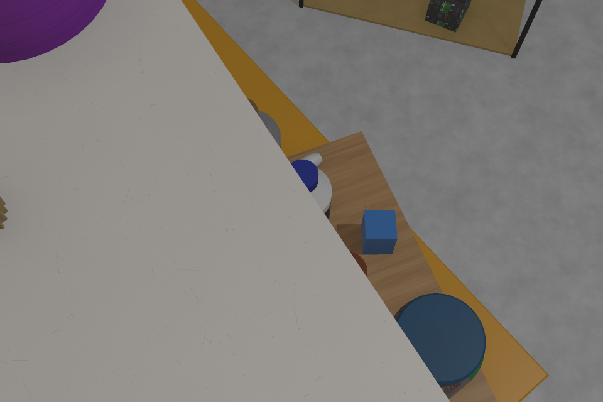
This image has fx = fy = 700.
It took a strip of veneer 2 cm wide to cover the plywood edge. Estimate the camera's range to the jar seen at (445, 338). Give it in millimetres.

roughly 589 mm

